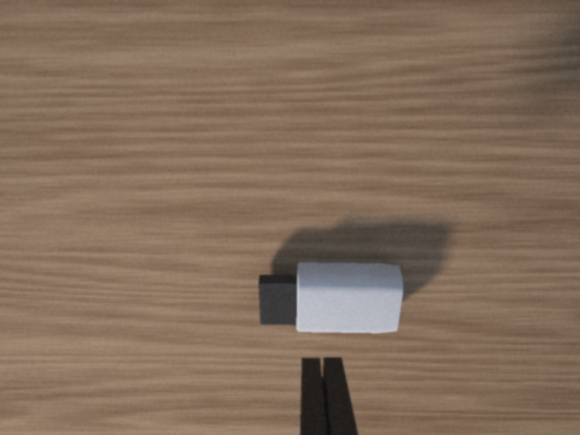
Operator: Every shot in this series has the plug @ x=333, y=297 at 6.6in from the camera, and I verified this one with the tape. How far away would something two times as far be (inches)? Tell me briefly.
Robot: It works out to 13.2in.
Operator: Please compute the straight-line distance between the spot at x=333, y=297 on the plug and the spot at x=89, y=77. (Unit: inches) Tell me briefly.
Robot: 4.1in
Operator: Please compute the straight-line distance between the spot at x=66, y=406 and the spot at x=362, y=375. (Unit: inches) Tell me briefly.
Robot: It comes to 5.3in.
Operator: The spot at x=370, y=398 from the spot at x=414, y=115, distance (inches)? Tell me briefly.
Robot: Straight line: 5.1in.
